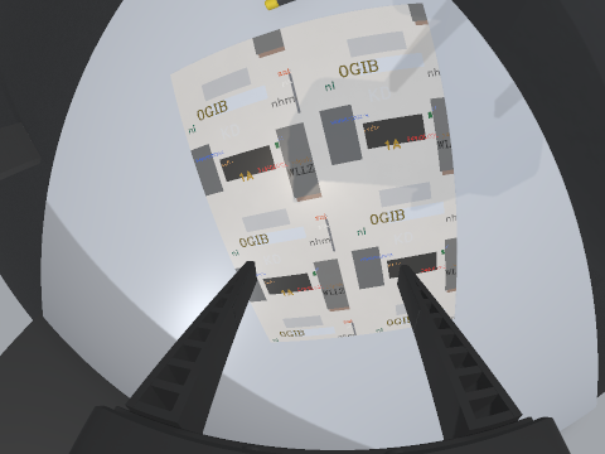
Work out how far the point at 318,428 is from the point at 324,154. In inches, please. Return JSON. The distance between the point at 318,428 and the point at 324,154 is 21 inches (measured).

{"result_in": 21}

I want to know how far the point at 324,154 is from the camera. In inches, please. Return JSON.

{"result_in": 9.3}

